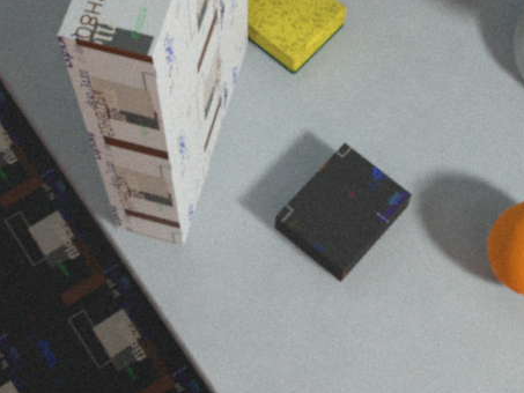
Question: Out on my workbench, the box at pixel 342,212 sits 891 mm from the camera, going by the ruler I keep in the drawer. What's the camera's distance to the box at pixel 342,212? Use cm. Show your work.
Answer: Depth ≈ 89.1 cm (given)
Answer: 89.1 cm
